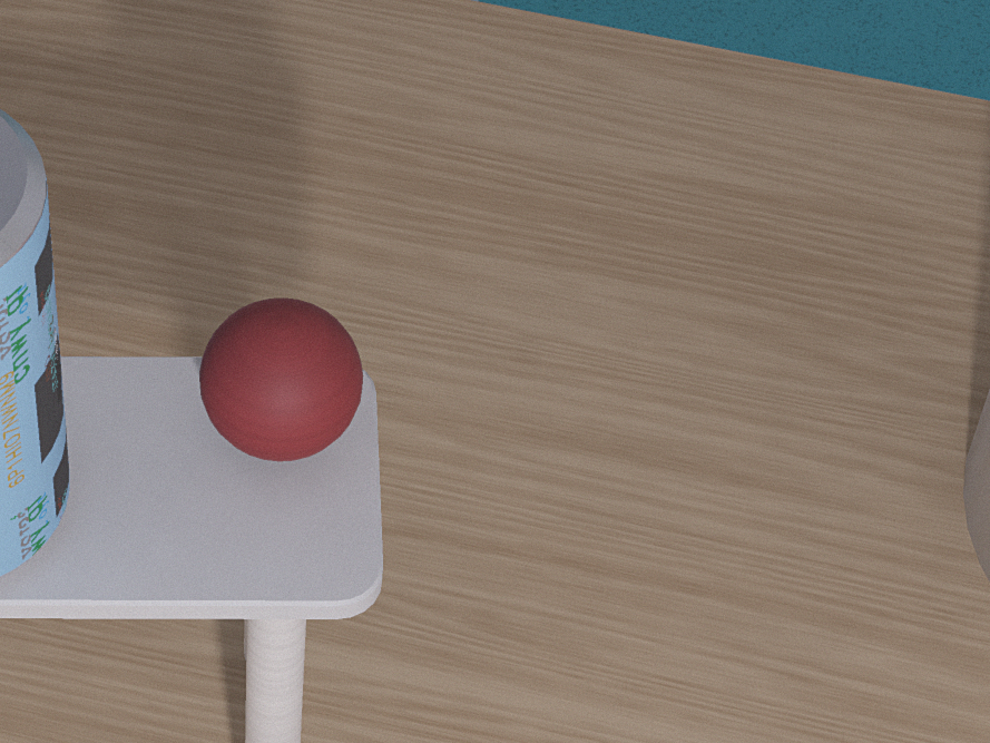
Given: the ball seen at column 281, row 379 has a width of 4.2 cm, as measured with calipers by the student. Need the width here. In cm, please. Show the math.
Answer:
Real span = 4.2 cm (your figure)
Answer: 4.2 cm
